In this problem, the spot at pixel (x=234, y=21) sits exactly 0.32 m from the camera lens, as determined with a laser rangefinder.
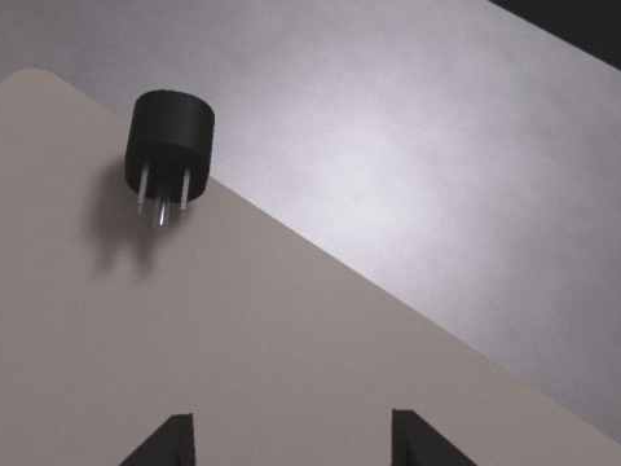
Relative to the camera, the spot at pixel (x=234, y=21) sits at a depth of 0.32 m.
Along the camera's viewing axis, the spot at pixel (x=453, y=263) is 0.288 m out.
